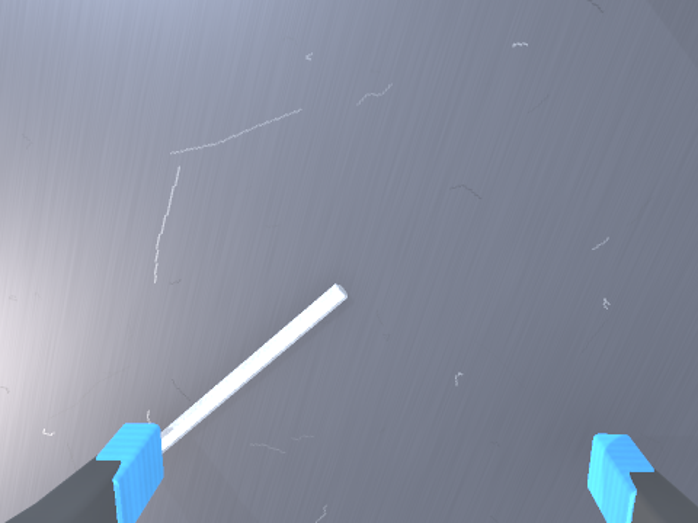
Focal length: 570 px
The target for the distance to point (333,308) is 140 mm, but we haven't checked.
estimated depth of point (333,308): 129 mm
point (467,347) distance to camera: 133 mm
